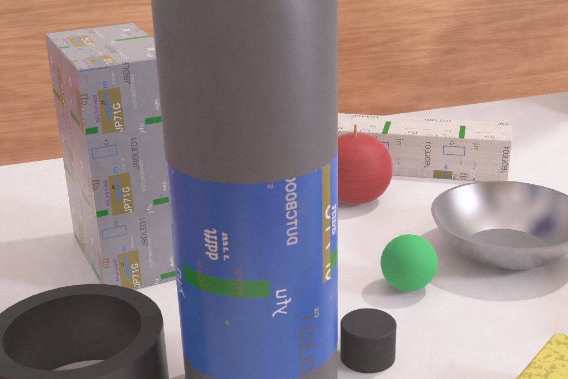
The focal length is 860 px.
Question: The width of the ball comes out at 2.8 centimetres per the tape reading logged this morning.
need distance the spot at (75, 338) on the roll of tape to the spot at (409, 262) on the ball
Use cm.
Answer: 16.1

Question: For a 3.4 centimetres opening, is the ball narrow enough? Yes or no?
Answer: Yes

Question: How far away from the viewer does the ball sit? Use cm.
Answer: 42.5

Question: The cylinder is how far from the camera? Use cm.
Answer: 37.1

